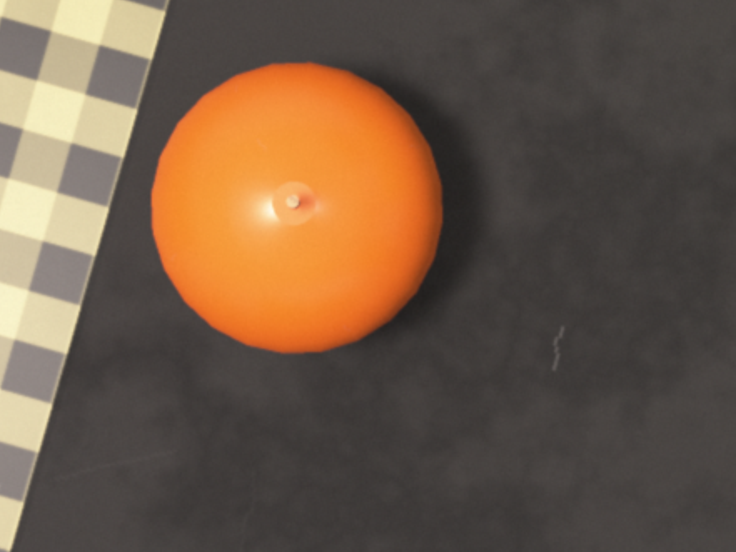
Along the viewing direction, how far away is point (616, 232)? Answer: 23.8 inches
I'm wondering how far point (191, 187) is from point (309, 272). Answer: 1.2 inches
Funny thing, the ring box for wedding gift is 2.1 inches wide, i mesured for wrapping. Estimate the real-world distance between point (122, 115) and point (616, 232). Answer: 26.2 inches
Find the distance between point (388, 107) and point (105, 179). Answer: 27.2 inches
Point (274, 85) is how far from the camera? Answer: 21.9 inches
